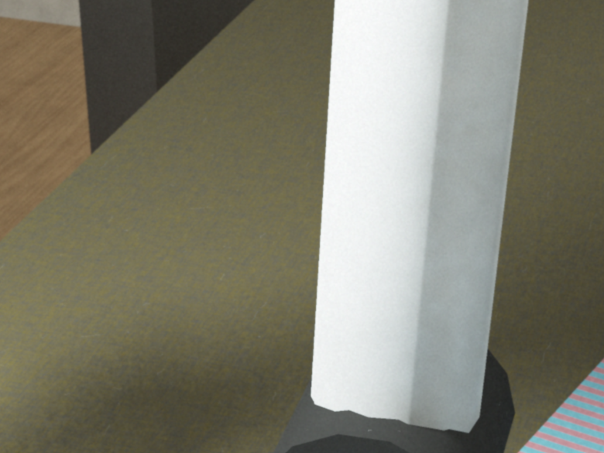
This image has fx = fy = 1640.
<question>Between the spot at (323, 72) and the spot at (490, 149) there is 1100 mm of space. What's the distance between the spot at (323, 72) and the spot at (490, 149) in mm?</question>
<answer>1100</answer>
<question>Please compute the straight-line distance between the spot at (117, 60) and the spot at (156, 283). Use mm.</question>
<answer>825</answer>
